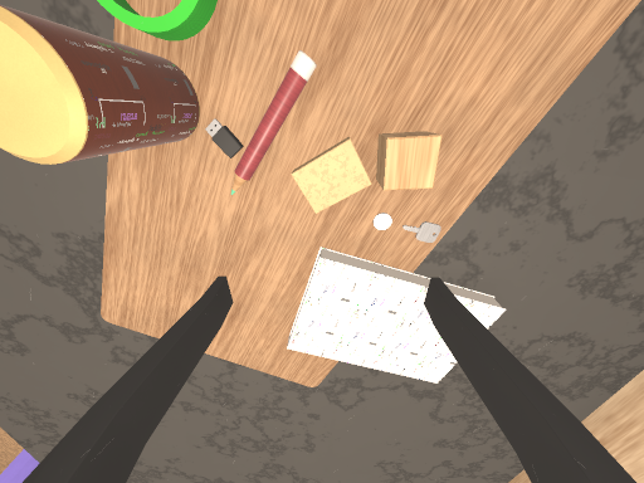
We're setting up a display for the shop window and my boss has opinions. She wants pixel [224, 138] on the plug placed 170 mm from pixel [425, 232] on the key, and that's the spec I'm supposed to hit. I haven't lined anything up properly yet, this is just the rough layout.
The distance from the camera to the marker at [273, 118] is 204 mm.
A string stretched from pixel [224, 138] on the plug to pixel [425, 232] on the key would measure 226 mm.
